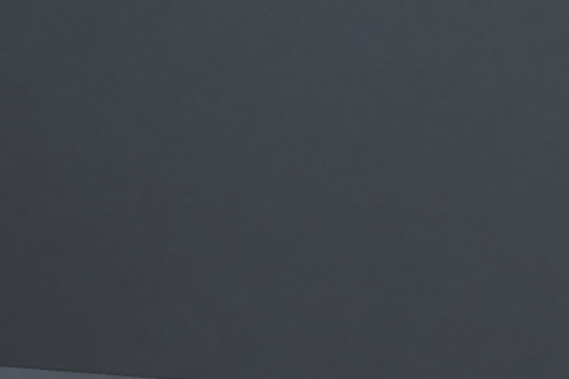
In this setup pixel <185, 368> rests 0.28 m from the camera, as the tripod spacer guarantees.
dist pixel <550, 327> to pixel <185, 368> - 0.04 m
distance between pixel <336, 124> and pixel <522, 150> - 0.02 m
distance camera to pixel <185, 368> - 0.28 m
